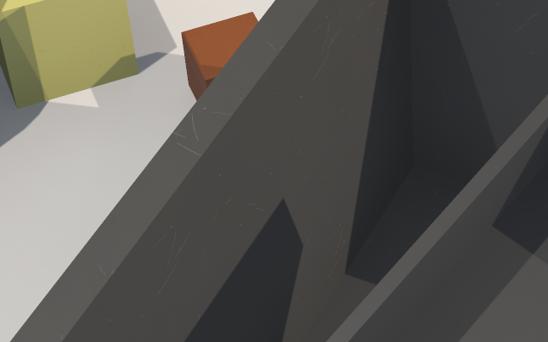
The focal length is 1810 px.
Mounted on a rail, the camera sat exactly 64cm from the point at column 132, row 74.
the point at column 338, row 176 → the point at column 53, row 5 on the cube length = 13cm
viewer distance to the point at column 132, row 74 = 64cm
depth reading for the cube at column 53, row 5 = 60.7cm
